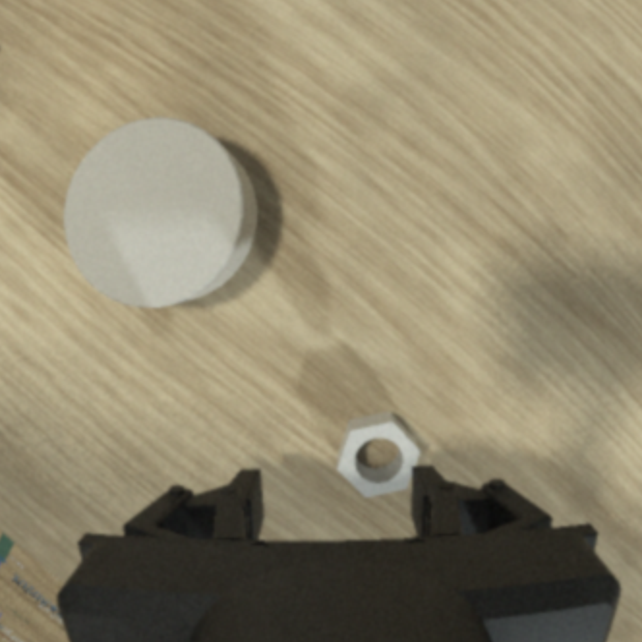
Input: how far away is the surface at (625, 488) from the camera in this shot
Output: 19 cm
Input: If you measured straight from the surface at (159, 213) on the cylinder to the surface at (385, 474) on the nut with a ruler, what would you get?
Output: 11.8 cm
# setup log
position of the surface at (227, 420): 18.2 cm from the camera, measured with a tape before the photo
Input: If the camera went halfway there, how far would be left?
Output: 9.1 cm
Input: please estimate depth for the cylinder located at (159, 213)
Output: 14.8 cm
